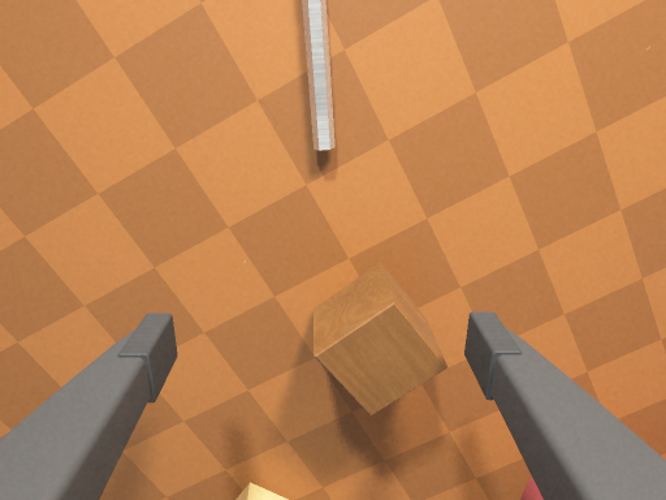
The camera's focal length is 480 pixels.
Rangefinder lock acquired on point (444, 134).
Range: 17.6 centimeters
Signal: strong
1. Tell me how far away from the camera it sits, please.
17.6 centimeters.
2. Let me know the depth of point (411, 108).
17.2 centimeters.
